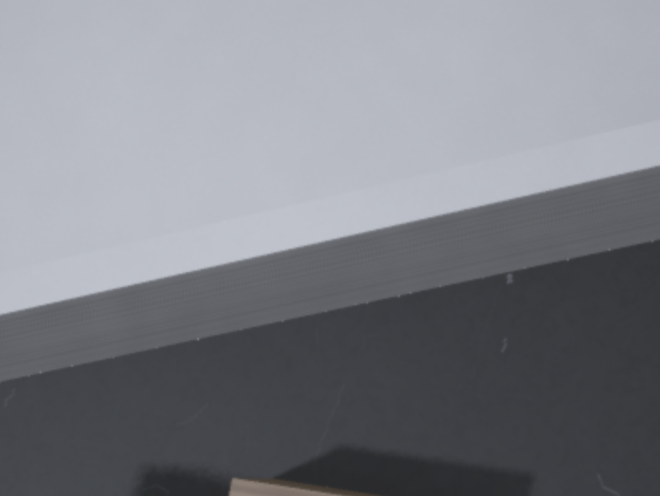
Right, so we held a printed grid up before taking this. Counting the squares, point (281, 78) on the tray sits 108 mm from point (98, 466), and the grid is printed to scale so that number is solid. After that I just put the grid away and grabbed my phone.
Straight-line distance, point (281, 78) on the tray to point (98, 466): 108 mm.
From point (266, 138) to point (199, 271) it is 66 mm.
